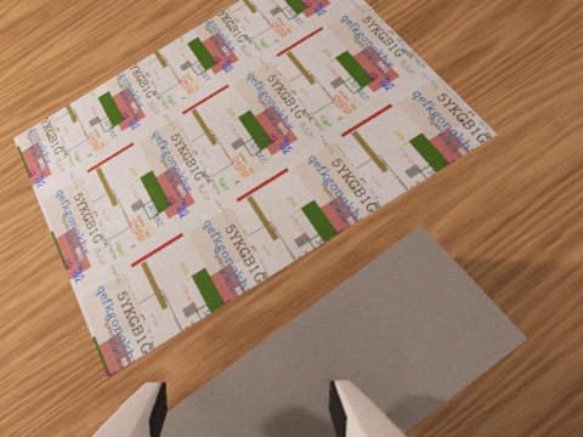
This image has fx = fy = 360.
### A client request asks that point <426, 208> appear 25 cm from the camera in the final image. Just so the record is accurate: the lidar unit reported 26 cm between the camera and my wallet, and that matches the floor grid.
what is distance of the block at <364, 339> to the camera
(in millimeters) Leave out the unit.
156

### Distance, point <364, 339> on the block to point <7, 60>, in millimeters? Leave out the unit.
375

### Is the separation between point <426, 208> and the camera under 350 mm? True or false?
True

